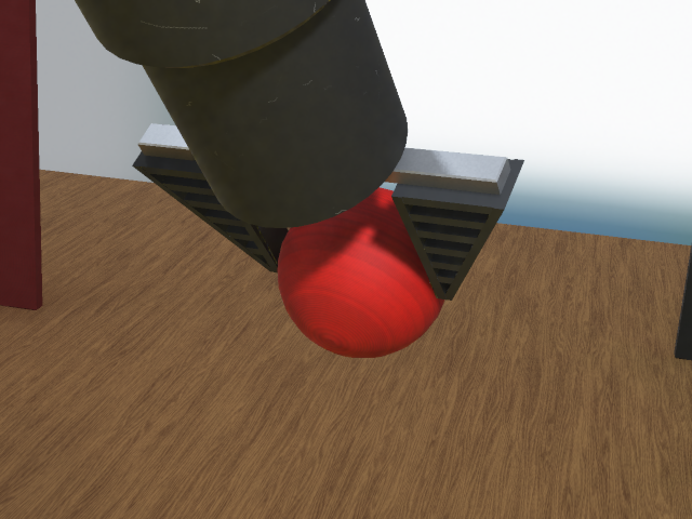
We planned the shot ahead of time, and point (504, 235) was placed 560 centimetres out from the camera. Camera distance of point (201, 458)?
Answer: approx. 325.3 centimetres
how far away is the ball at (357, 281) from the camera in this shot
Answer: approx. 46.4 centimetres
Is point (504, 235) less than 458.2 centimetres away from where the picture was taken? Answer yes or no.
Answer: no
